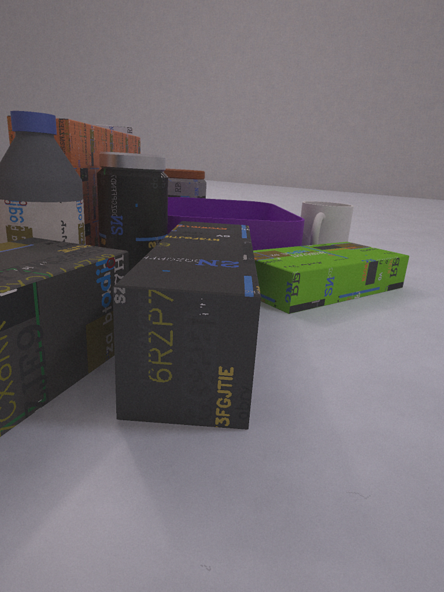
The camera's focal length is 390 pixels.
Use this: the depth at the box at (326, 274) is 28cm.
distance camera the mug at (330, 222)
~40.8cm.

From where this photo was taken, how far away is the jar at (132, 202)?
~28.4cm.

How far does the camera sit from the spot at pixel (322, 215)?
~39.5cm.

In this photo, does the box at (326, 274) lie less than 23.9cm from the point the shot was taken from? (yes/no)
No.

